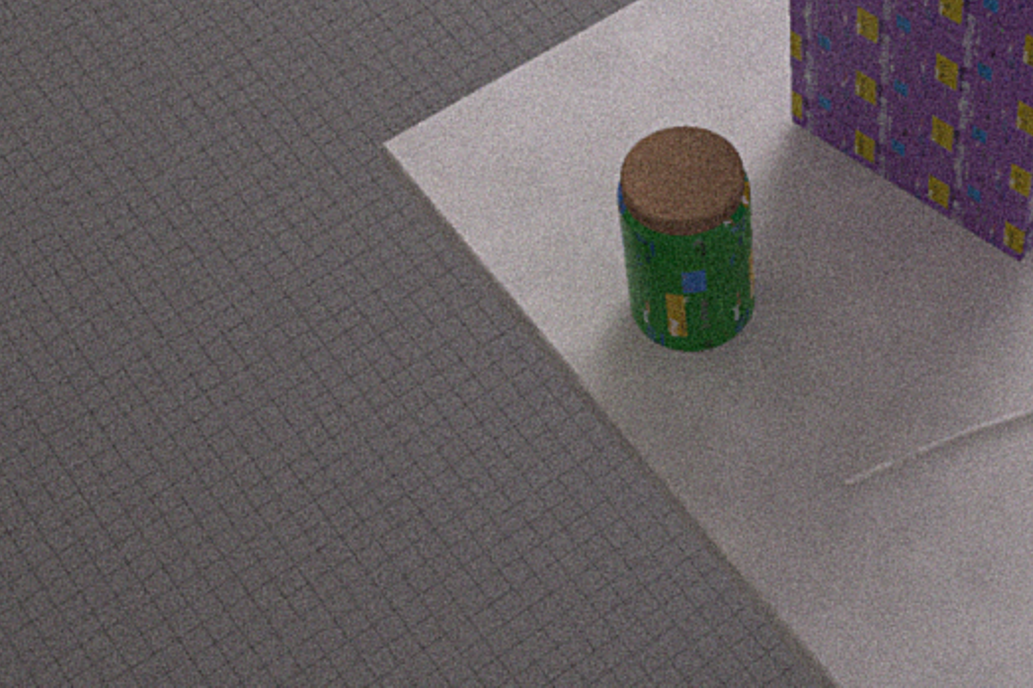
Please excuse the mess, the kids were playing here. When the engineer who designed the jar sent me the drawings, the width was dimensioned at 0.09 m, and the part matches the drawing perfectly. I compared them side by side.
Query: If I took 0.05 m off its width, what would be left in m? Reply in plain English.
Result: That comes to 0.04 m.
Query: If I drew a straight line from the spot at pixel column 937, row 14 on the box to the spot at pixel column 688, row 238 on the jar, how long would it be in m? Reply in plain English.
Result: I get 0.23 m.
